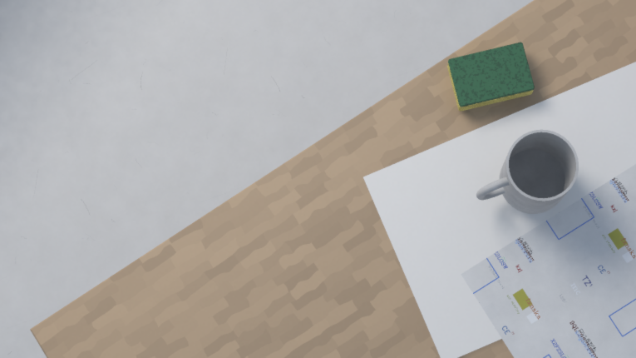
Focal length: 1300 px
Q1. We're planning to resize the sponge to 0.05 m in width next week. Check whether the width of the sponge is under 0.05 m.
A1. no

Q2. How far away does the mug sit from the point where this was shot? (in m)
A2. 1.6 m

